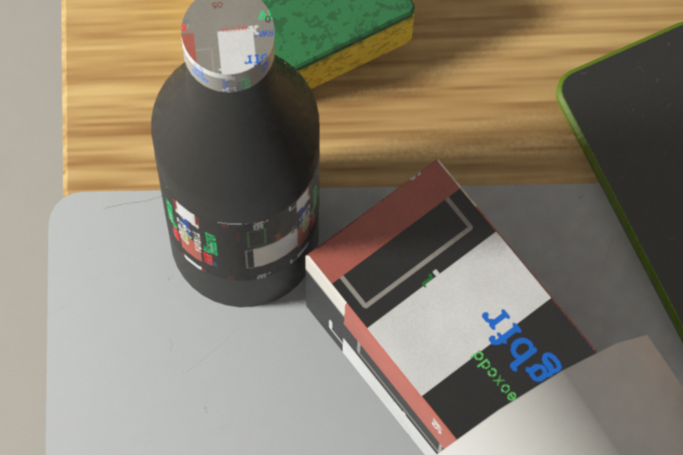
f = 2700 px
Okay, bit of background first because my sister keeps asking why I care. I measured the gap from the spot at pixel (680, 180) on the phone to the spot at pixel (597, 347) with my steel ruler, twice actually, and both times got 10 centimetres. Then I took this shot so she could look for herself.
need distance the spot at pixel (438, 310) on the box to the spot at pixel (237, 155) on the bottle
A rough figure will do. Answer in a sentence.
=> I get 16 centimetres.
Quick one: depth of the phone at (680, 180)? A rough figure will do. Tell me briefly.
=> 144 centimetres from the camera.
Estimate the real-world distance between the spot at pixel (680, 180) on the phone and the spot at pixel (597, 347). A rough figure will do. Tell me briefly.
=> According to the information above, 10 centimetres.
